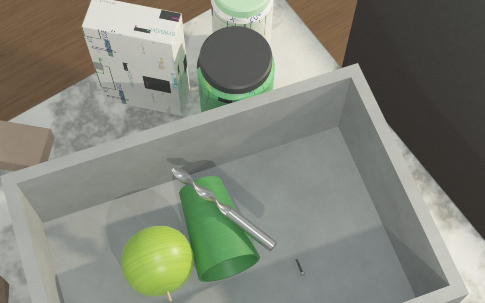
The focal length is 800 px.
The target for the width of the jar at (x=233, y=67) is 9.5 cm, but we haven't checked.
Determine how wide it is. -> Around 8.1 cm, I'd say.
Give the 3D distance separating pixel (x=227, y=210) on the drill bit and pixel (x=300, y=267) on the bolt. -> About 10.9 cm, straight-line.
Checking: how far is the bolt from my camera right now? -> Looks like 85.7 cm.
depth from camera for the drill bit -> Roughly 81.6 cm from the viewpoint.
